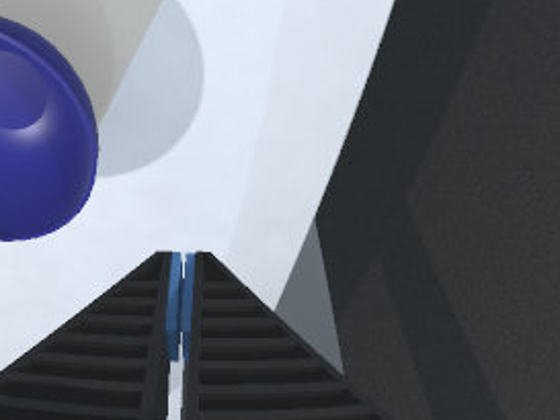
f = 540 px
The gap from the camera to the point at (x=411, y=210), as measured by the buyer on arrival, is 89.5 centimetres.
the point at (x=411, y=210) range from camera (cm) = 89.5
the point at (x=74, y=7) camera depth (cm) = 37.8
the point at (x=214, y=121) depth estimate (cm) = 46.5
